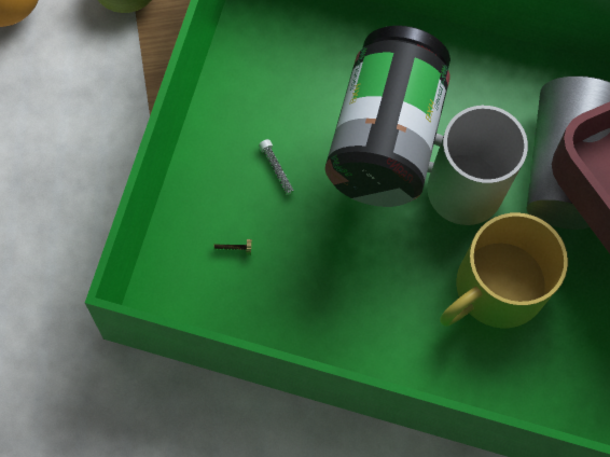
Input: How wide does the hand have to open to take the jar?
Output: 7.9 cm
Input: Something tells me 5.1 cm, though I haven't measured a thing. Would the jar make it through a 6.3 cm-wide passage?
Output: nope
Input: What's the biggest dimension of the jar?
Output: 14.9 cm
